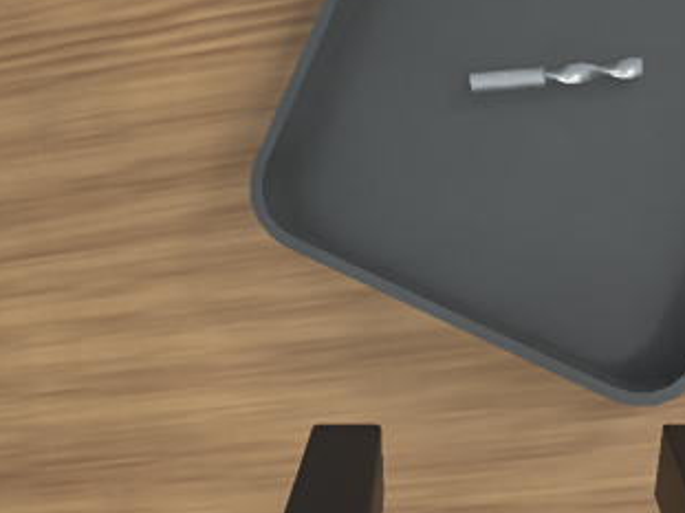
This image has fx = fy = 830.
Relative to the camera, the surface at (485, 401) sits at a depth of 13 in.
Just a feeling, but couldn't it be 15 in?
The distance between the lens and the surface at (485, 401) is 13 in.
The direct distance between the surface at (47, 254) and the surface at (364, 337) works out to 6 in.
